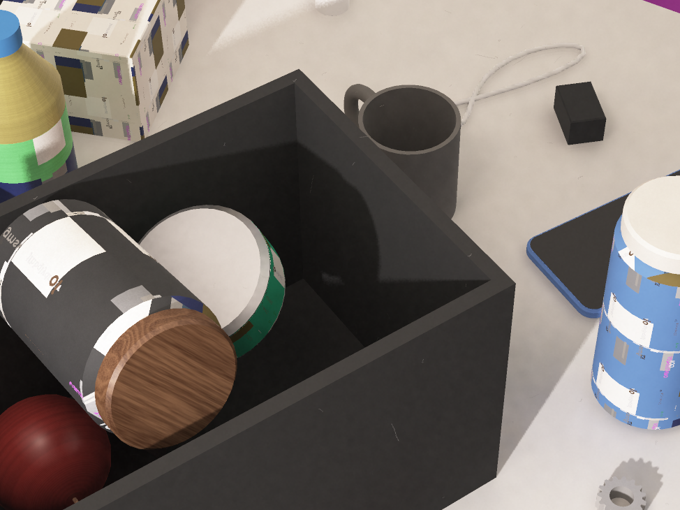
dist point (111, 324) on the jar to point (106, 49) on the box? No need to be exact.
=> 37 centimetres
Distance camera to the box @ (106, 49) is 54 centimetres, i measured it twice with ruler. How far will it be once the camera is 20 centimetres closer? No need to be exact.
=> 34 centimetres
